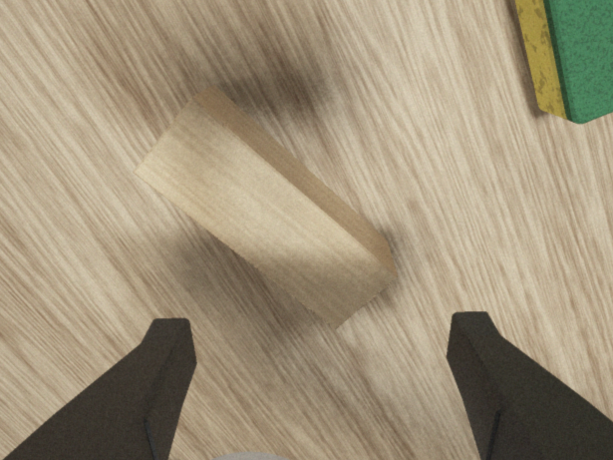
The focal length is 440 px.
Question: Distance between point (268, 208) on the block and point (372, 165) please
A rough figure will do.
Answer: I get 5 cm.

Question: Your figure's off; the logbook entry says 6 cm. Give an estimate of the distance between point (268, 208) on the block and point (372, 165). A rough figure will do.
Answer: 6 cm

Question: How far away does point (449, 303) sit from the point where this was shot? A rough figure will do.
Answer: It's 24 cm away.

